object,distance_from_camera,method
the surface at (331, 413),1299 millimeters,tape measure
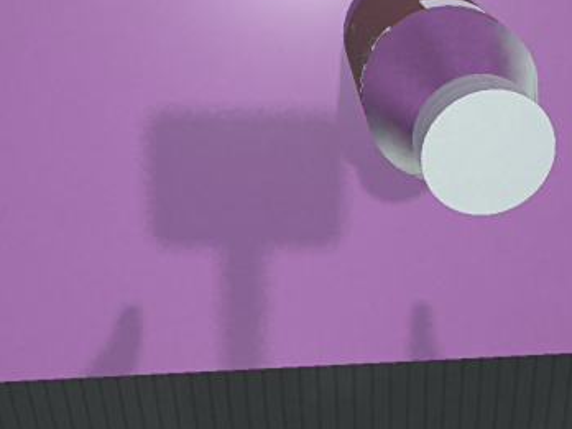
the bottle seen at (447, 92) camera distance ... 150 millimeters
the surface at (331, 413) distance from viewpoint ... 1299 millimeters
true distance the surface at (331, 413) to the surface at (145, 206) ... 1082 millimeters
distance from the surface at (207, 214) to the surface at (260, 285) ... 37 millimeters
